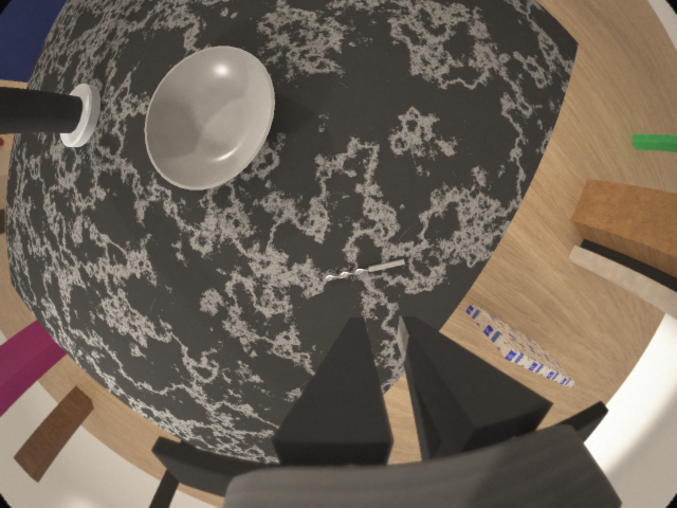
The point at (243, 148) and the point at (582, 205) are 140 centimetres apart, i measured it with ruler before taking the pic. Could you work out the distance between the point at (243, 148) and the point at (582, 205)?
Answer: 140 centimetres.
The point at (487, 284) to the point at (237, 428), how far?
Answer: 103.9 centimetres.
